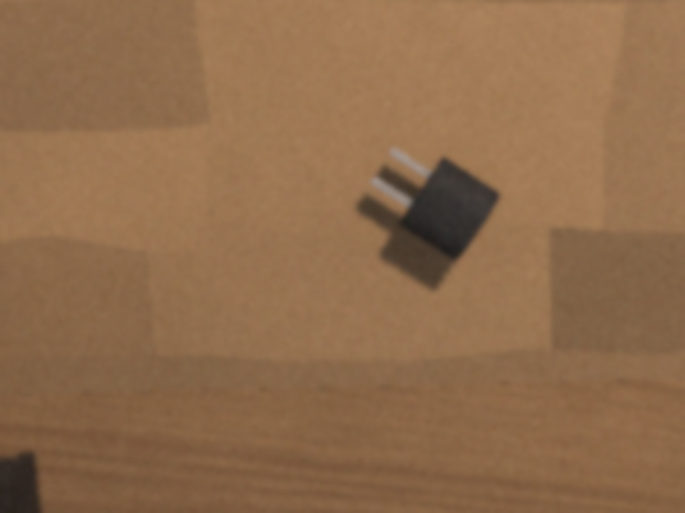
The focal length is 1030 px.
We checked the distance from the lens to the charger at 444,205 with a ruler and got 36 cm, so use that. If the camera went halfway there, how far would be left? It works out to 18 cm.
